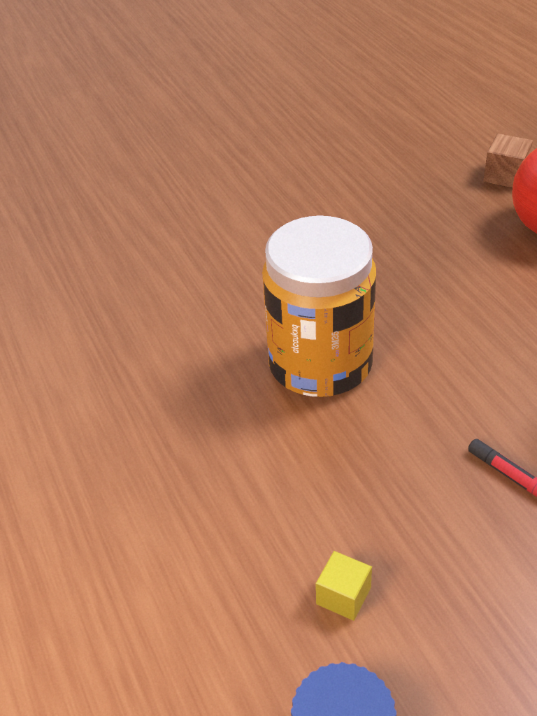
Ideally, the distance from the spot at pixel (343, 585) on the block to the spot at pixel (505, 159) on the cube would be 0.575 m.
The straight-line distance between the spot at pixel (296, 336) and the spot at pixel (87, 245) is 0.251 m.
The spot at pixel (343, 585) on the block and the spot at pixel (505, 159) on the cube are 0.423 m apart.
